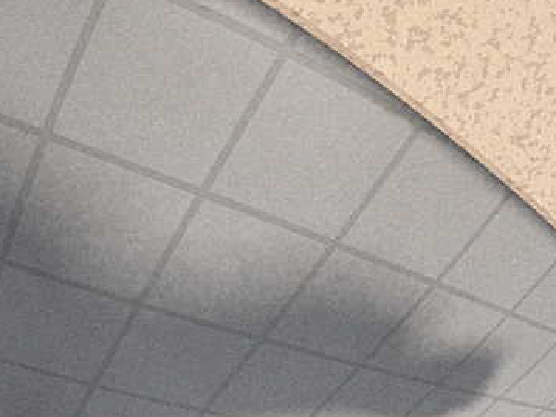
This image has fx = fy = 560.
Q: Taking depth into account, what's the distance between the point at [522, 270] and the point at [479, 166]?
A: 1.1 inches
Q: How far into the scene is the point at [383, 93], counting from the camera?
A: 2.8 inches
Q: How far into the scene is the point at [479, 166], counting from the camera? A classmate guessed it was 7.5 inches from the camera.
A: 3.2 inches
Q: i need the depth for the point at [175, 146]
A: 2.8 inches
